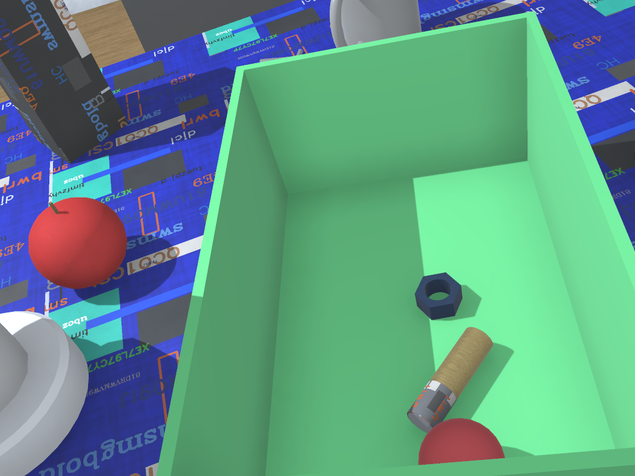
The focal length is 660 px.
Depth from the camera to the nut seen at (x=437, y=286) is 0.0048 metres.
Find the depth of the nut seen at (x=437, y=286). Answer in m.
It looks closer to 0.427 metres, so I'd double-check that 0.0048 metres.

